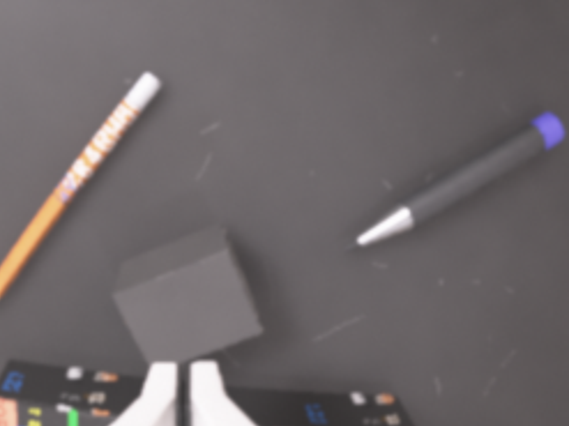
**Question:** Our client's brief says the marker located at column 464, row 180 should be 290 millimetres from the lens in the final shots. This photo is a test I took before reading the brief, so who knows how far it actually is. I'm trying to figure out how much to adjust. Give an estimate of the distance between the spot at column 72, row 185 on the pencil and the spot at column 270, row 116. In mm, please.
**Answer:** 90 millimetres

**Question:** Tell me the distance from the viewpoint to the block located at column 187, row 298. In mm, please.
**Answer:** 203 millimetres

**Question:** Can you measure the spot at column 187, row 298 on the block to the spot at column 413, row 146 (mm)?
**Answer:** 124 millimetres

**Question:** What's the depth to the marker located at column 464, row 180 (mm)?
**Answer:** 238 millimetres

